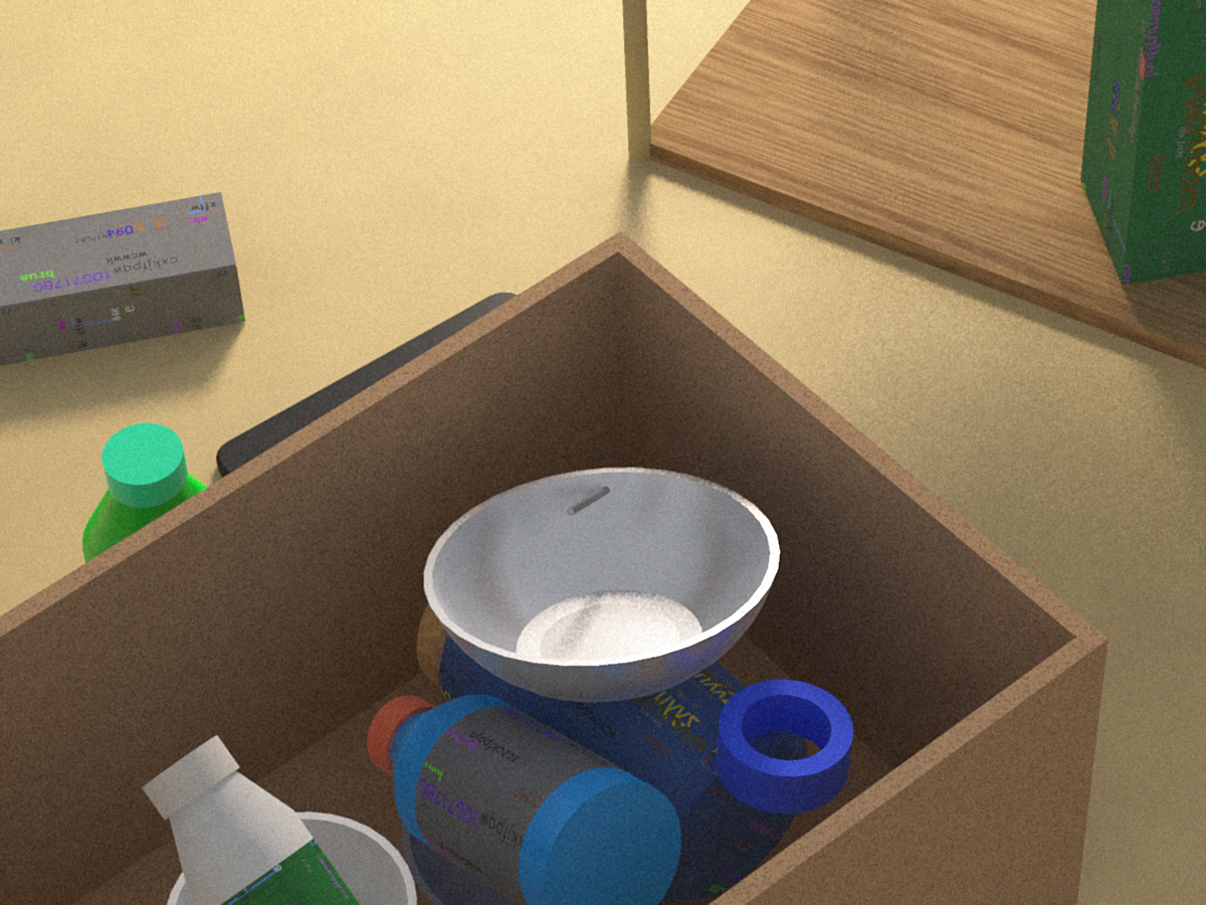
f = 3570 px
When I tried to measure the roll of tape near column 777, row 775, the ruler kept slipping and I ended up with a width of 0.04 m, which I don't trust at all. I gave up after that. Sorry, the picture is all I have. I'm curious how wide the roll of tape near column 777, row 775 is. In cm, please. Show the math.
Depth ≈ 124.6 cm
Endpoints: (718, 741), (850, 752)
Apparent size = √((850 - 718)² + (752 - 741)²) = 132 px
Actual size = depth · apparent size / focal length = 124.6 · 132 / 3570 = 4.6 cm
